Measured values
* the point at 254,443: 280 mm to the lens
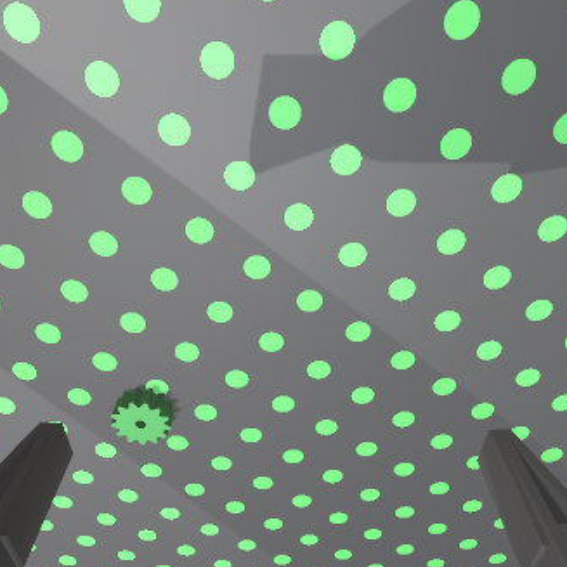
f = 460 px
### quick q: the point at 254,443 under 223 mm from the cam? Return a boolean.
false

